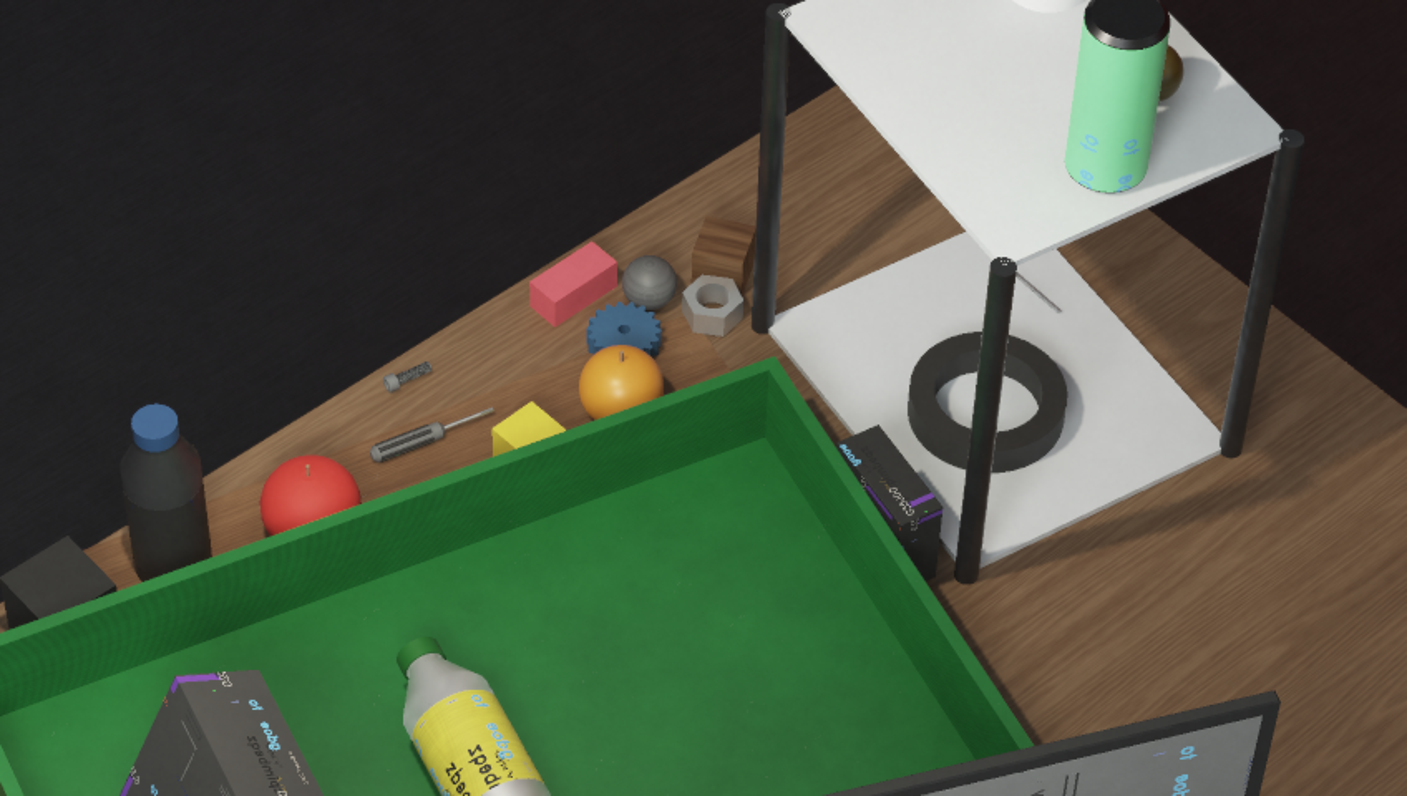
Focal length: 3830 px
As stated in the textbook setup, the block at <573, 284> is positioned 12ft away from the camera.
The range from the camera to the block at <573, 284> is 12ft.
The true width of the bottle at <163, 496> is 0.2ft.
